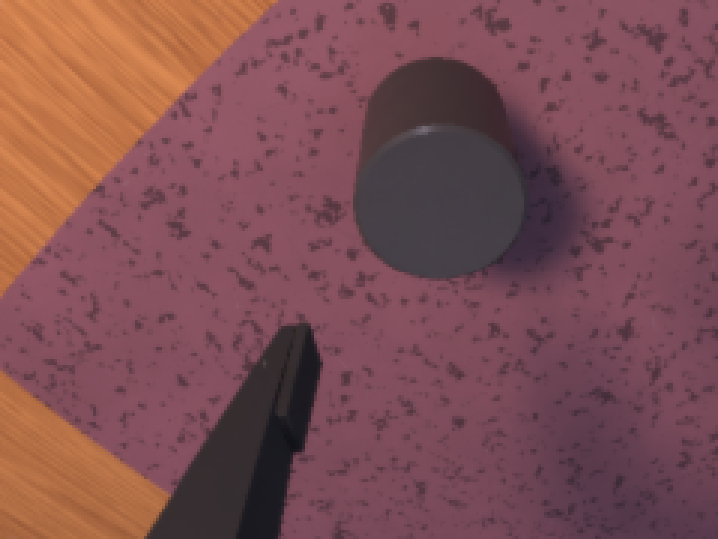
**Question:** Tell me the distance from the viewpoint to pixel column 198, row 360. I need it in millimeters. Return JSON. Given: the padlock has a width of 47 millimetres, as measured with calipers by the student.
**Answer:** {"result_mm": 318}

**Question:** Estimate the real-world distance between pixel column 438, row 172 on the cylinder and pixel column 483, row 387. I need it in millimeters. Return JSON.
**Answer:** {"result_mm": 133}

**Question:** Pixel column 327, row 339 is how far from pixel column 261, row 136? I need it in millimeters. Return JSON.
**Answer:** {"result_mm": 82}

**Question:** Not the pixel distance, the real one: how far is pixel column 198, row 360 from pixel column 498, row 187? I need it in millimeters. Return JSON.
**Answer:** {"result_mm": 156}

